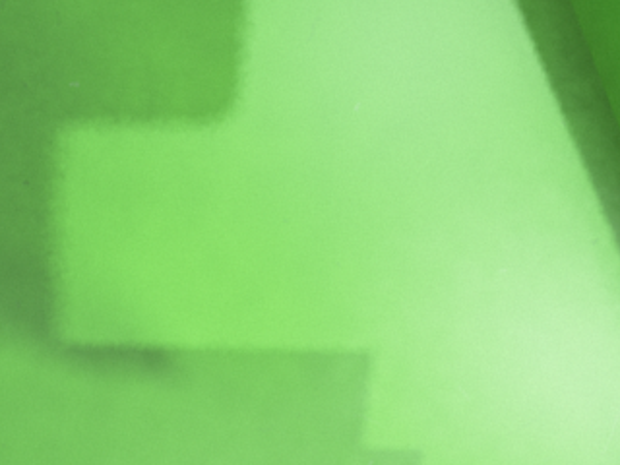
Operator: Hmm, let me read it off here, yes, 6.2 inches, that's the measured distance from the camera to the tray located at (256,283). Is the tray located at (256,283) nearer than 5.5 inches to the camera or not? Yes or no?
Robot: no
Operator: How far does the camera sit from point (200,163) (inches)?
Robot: approx. 5.8 inches
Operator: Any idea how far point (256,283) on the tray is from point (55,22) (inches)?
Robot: approx. 3.1 inches
